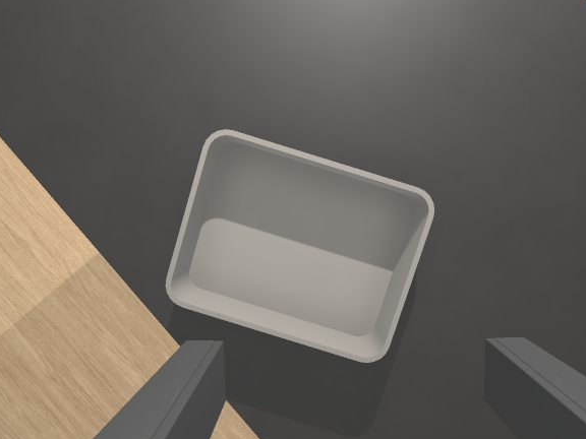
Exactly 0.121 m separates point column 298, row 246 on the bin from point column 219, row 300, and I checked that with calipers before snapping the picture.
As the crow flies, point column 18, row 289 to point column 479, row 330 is 1.832 m.
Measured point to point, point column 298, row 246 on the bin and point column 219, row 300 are 0.121 m apart.
